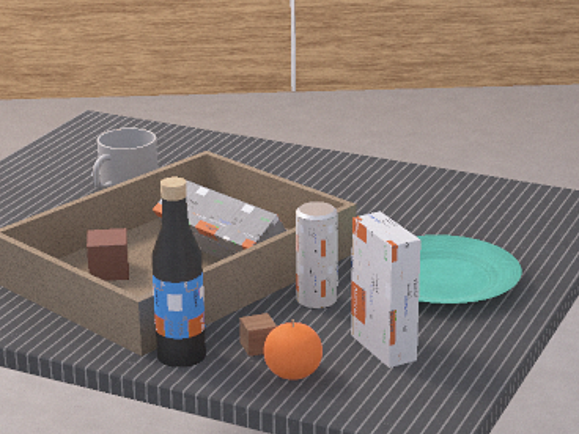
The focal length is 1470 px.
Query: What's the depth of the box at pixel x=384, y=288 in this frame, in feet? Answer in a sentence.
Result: It's 5.7ft away.
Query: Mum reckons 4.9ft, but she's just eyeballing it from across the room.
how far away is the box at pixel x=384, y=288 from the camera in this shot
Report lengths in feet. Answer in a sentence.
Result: It's roughly 5.7ft from the lens.
